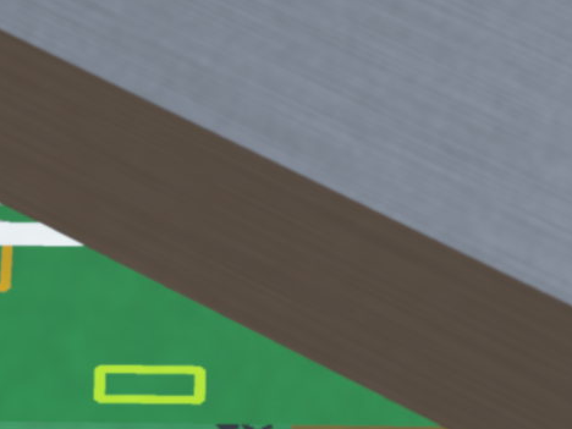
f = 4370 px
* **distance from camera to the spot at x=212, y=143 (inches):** 9.3
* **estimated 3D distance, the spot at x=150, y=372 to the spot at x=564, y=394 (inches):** 4.9
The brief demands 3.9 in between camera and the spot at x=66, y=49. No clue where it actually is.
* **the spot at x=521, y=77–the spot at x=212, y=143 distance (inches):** 0.7
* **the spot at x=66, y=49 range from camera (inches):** 9.5
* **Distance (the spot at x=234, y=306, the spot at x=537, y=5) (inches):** 0.9
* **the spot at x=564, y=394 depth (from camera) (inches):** 9.1
